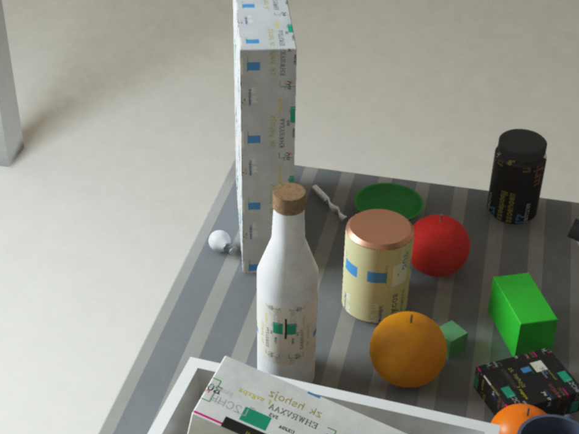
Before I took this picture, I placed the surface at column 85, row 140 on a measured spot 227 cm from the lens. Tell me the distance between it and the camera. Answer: 227 cm
